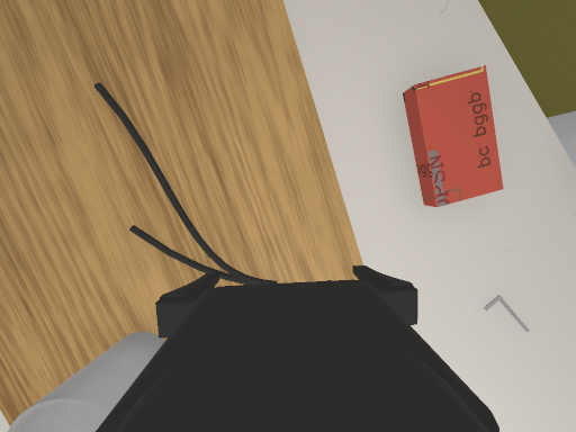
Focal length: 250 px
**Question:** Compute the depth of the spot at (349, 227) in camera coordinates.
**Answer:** ~26.2cm

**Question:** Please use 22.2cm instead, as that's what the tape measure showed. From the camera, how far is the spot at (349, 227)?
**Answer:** 22.2cm

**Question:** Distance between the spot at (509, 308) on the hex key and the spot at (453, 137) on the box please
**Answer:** ~17.4cm

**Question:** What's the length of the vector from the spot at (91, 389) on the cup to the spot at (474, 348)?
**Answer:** ~31.7cm

